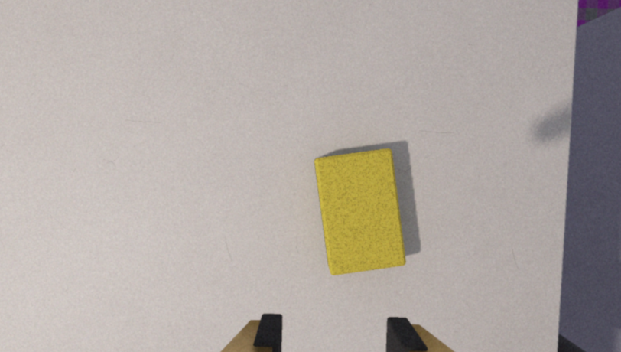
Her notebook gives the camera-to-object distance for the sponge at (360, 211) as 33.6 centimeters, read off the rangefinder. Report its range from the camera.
33.6 centimeters.

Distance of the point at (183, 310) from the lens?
36.1 centimeters.

